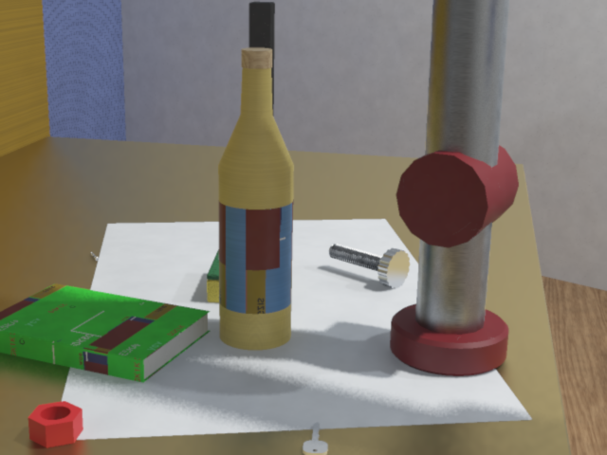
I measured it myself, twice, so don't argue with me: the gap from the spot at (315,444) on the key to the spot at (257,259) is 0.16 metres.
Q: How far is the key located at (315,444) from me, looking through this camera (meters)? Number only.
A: 0.562
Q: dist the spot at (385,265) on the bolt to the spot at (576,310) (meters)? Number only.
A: 1.715
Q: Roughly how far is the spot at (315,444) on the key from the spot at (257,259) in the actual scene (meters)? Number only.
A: 0.16
